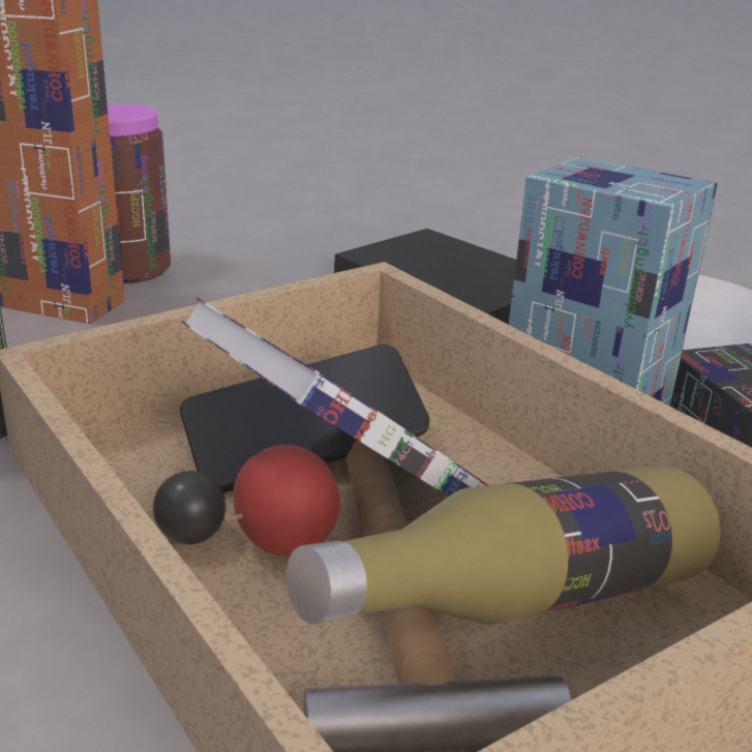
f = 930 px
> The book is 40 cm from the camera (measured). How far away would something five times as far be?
200 cm
